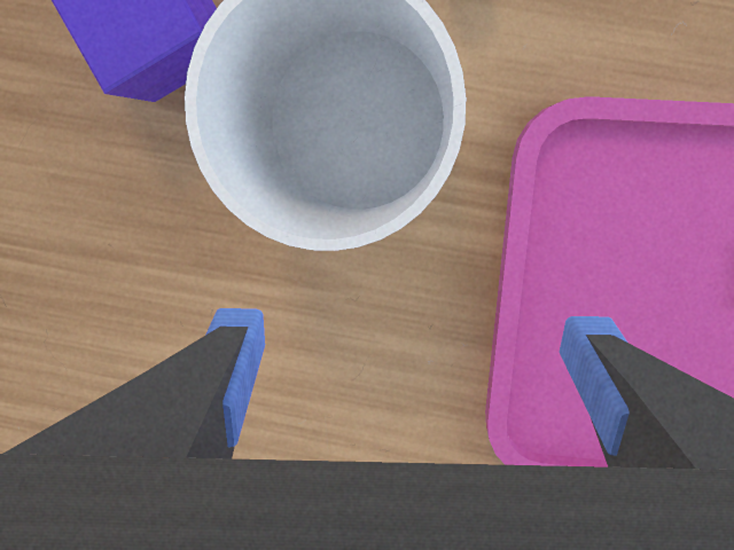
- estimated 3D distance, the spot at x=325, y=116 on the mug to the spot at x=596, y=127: 10 centimeters
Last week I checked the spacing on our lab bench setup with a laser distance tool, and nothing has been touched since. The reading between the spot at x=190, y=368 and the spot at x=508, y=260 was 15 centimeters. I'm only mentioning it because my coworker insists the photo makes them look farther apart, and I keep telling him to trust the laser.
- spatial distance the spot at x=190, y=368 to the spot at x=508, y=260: 15 centimeters
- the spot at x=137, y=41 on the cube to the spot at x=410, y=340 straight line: 14 centimeters
